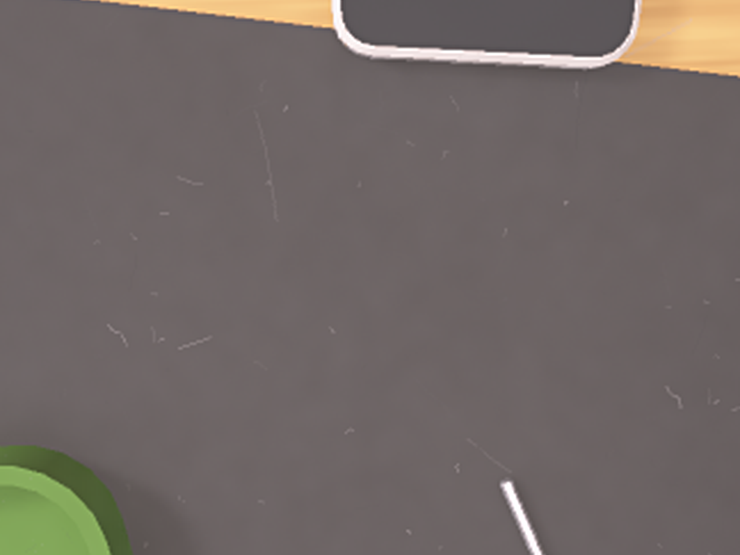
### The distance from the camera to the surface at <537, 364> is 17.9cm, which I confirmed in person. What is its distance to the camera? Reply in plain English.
17.9cm from the camera.

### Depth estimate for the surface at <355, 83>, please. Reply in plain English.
16.9cm.

